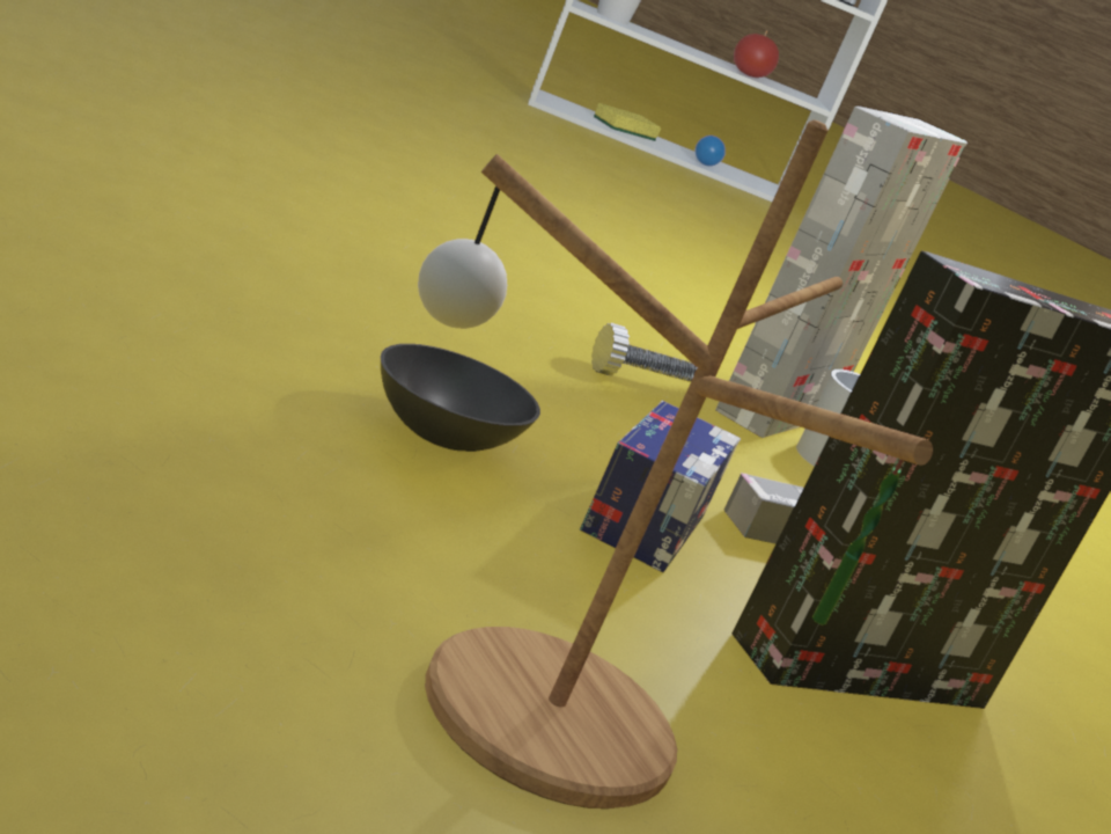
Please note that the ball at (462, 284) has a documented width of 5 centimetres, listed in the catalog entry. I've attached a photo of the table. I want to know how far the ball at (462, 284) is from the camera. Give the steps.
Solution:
Actual size ≈ 5.0 cm (as stated)
Endpoints: (418, 283), (506, 283)
Apparent size = 506 - 418 = 88 px
Focal length ≈ 1430 px
Depth = focal length * actual size / apparent size = 1430 * 5.0 / 88 = 81.2 cm
